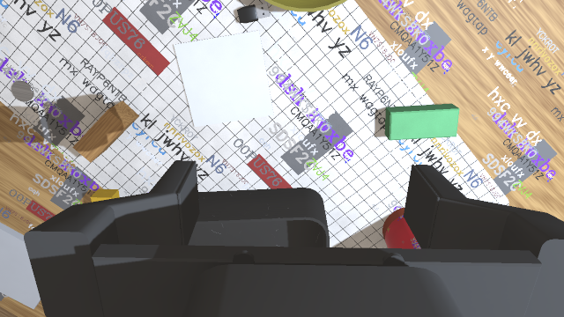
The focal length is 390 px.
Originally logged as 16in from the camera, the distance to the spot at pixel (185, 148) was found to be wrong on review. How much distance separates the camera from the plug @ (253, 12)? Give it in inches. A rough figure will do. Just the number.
15

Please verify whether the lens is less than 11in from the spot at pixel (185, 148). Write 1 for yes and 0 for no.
0

